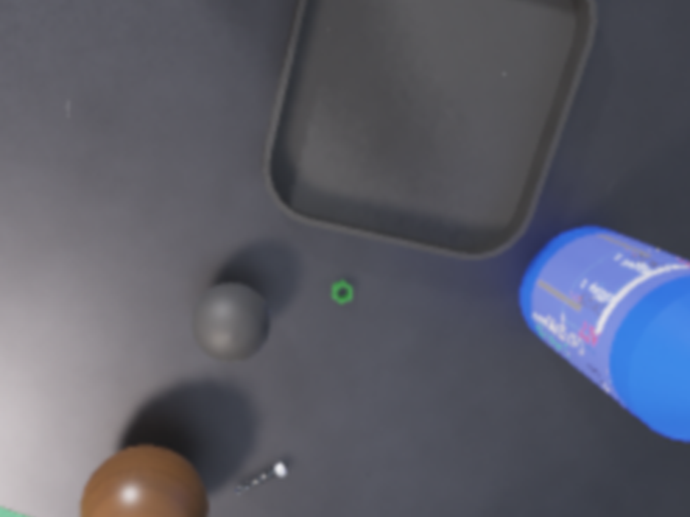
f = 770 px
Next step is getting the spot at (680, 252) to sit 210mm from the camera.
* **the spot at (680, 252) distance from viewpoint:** 428mm
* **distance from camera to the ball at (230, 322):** 357mm
